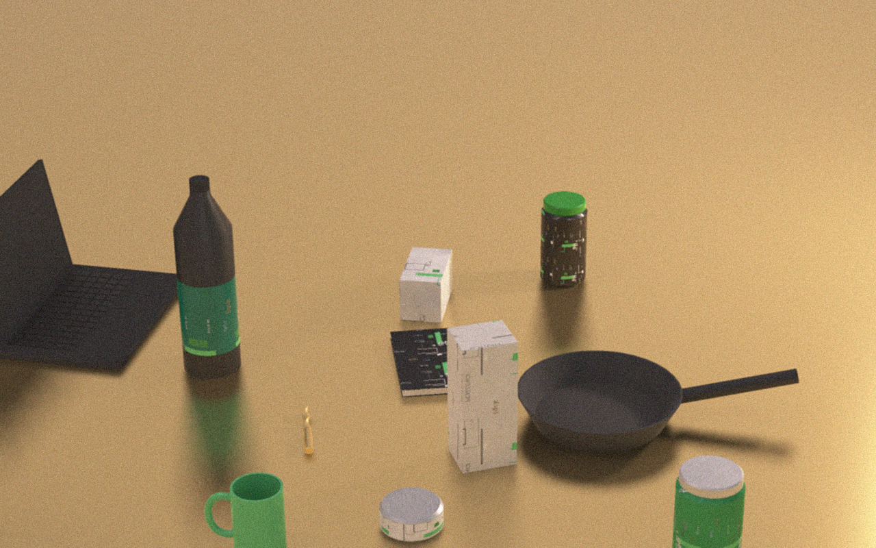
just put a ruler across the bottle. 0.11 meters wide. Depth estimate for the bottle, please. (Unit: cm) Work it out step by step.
Real span = 11.0 cm, as given
Endpoints: (176, 279), (235, 274)
Apparent span = sqrt((235 - 176)**2 + (279 - 274)**2) = 59 px
Focal length ~ 1870 px
Distance from the camera = focal length * real span / apparent span = 1870 * 11.0 / 59 = 348.6 cm
